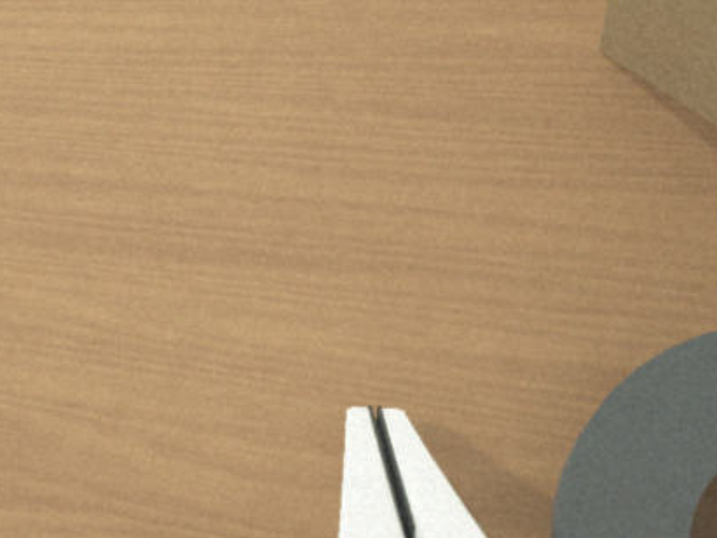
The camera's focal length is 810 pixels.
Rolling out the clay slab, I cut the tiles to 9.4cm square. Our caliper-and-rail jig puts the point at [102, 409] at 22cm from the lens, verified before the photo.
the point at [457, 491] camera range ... 19.9cm
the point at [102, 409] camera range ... 22cm
